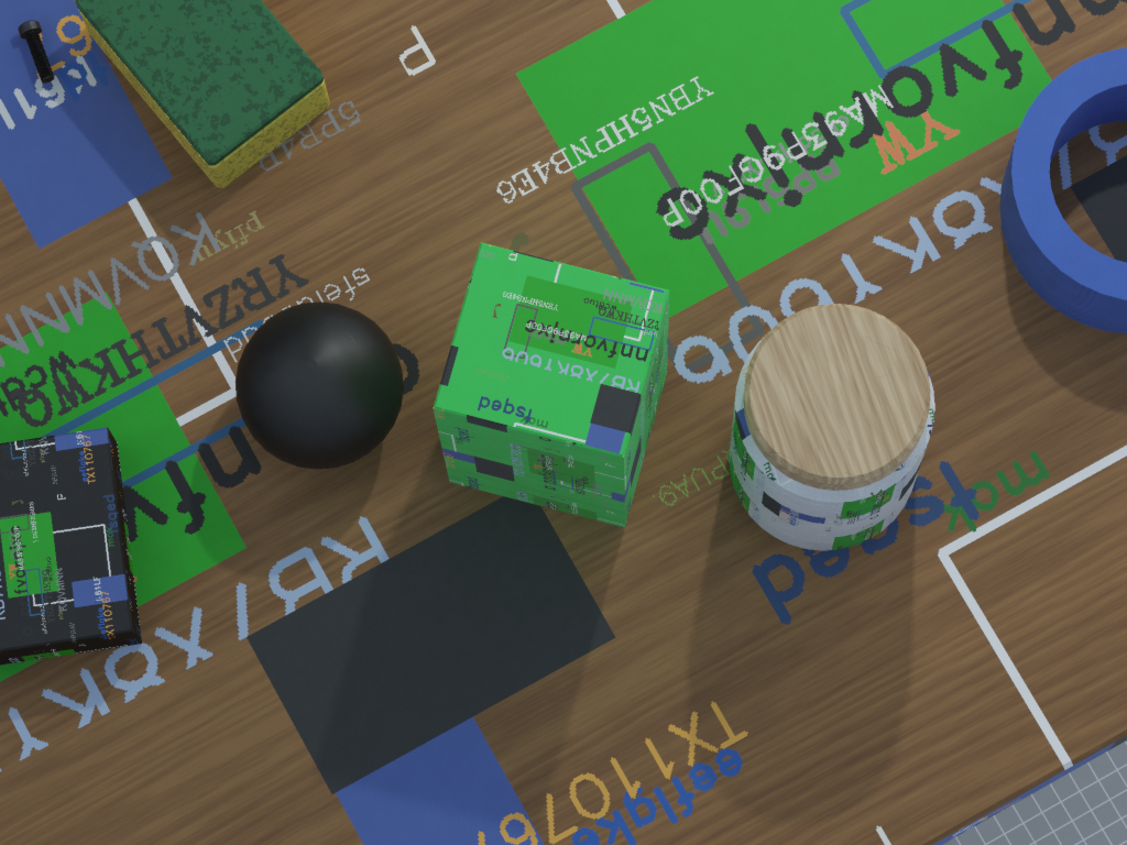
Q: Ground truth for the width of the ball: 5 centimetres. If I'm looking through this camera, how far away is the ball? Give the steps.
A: Actual size = 5.0 cm (as stated)
Opposite edges: (240, 411), (397, 359)
Size in pixels = sqrt((397 - 240)**2 + (411 - 359)**2) = 165 px
Focal length ~ 3600 px
Distance from the camera = focal length * actual size / size in pixels = 3600 * 5.0 / 165 = 109.1 cm
